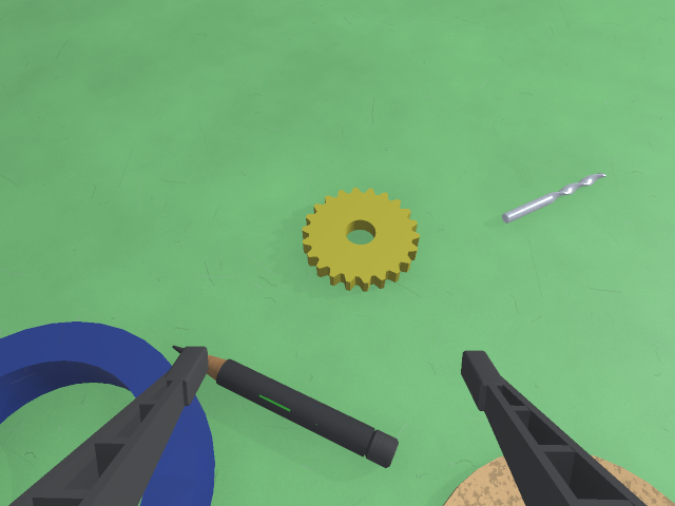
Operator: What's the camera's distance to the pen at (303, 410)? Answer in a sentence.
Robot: The z-distance from the camera to the pen at (303, 410) is 17 cm.
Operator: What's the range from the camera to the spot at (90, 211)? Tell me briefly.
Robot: The spot at (90, 211) is at a depth of 23.3 cm.
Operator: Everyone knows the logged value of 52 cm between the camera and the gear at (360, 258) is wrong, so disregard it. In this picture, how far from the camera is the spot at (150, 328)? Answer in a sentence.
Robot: The distance from the camera to the spot at (150, 328) is 19.9 cm.
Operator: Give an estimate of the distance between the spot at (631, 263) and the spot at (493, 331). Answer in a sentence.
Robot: Taking depth into account, the spot at (631, 263) and the spot at (493, 331) are 7.5 cm apart.
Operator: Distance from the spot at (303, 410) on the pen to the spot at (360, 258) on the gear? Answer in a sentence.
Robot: The segment joining the spot at (360, 258) on the gear and the spot at (303, 410) on the pen has a length of 6.9 cm.
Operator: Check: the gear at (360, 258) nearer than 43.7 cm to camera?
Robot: yes
